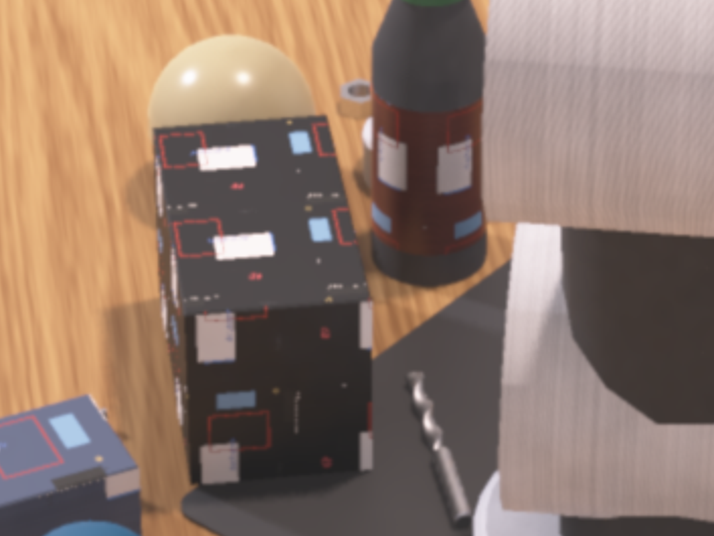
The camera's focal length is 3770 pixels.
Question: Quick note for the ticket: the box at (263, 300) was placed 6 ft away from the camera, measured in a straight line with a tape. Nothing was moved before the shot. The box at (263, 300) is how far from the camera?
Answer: 6 ft

